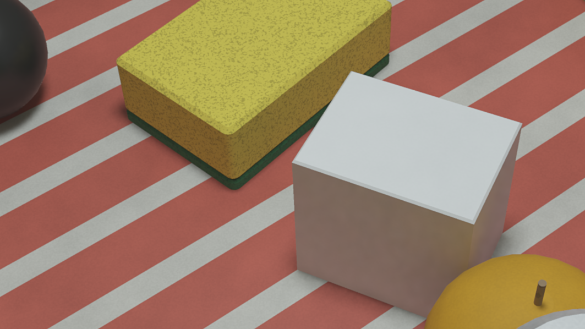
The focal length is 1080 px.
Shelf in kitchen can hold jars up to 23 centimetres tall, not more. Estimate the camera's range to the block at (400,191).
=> 35.5 centimetres
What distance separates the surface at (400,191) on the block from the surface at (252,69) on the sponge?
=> 10.7 centimetres
